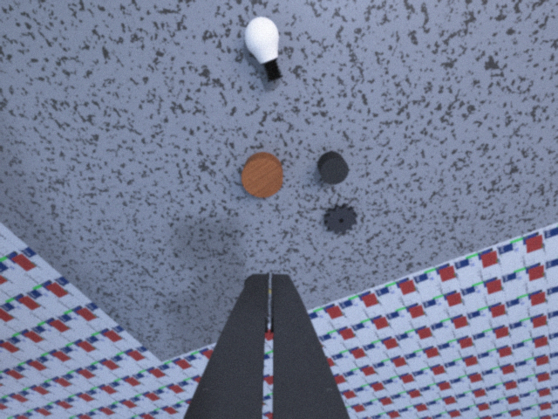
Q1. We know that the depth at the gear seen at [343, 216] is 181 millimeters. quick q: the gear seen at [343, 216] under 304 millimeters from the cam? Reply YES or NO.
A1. YES

